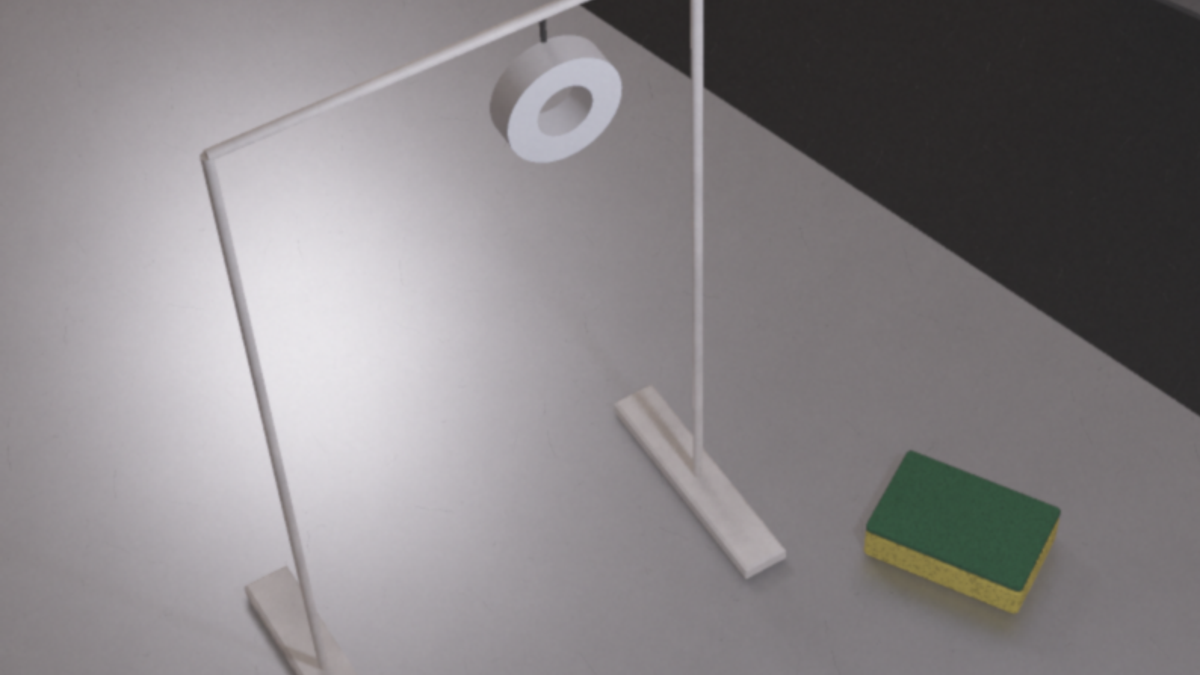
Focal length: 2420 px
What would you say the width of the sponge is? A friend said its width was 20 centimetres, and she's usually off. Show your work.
Depth ≈ 152.6 cm
Endpoints: (939, 583), (982, 477)
Span in the image = sqrt((982 - 939)^2 + (583 - 477)^2) = 114 px
Physical span = depth * span in the image / focal length = 152.6 * 114 / 2420 = 7.2 cm
